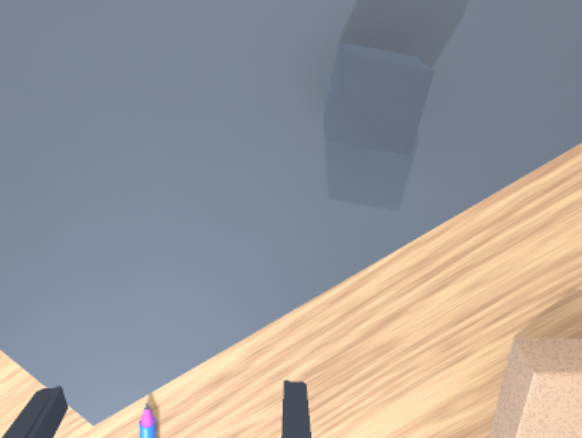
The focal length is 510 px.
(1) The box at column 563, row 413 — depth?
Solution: About 22.1 centimetres
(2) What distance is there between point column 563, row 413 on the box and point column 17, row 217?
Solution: About 24.1 centimetres
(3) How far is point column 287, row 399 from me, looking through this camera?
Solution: About 12 centimetres
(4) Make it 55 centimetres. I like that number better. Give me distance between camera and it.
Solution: About 12 centimetres
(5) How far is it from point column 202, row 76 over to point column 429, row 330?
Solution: About 14.6 centimetres
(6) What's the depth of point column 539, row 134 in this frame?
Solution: About 18.6 centimetres
